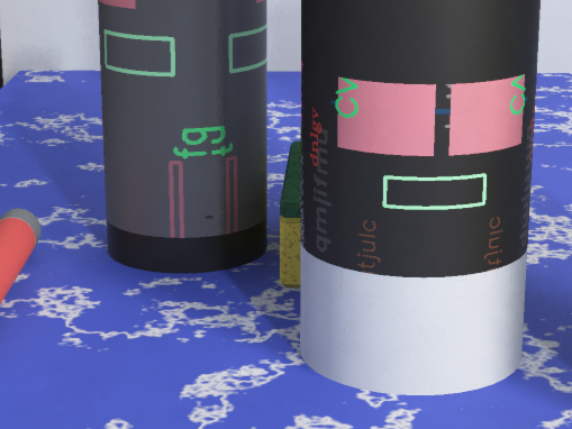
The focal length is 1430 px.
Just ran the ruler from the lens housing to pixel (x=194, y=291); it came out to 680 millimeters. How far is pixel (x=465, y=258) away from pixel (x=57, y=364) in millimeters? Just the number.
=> 175
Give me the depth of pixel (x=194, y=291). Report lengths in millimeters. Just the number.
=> 680
